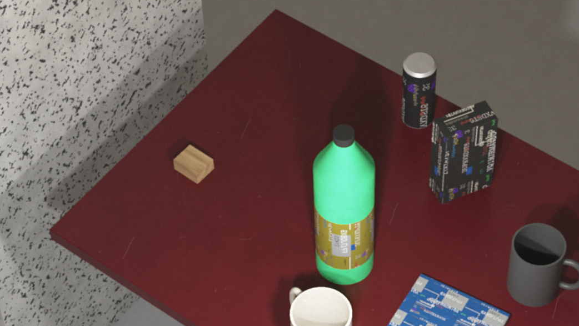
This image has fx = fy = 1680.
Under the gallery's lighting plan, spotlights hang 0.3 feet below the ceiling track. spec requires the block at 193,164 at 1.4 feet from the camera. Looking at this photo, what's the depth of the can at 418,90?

About 8.7 feet from the camera.

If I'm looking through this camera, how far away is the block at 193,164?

Close to 8.8 feet.

